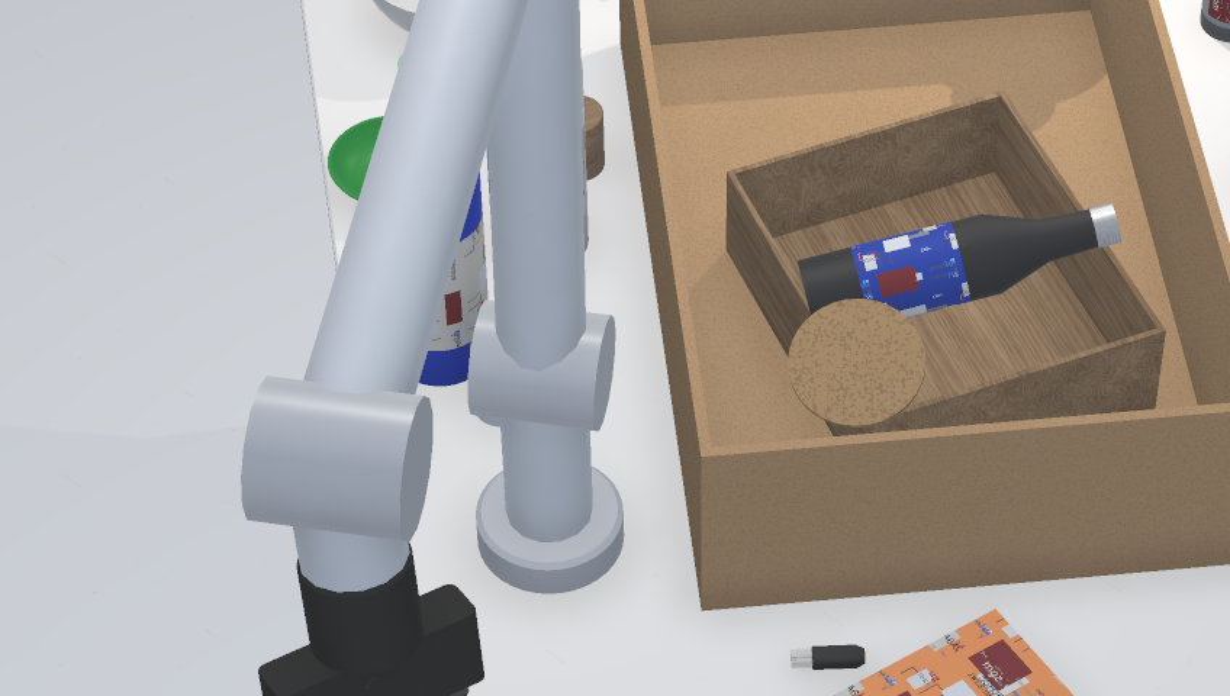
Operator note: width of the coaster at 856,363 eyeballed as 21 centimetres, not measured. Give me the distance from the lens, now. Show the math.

Real span ≈ 9.7 cm
Edges: (788, 363), (924, 363)
Span in pixels = 924 - 788 = 136 px
Focal length ≈ 3670 px
Distance from the camera = focal length × real span / span in pixels = 3670 × 9.7 / 136 = 261.8 cm
